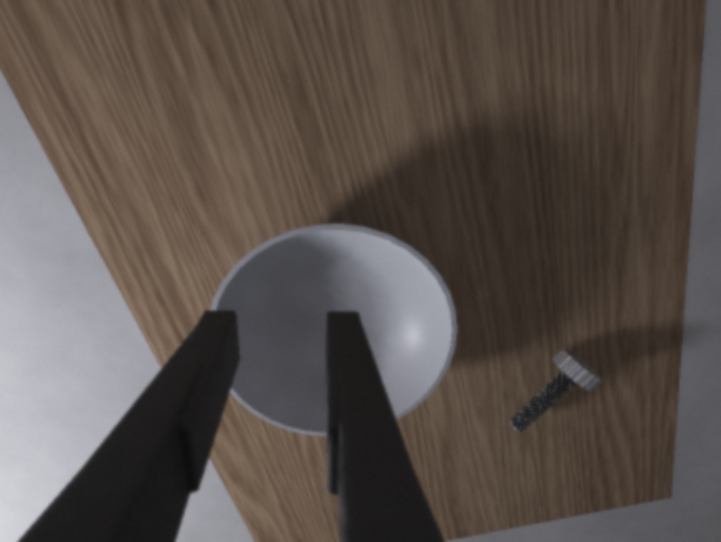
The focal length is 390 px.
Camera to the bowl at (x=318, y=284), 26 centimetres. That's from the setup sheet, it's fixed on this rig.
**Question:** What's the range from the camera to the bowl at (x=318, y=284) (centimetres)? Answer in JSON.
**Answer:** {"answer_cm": 26}

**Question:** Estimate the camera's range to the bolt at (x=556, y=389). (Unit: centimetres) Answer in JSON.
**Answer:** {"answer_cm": 30}

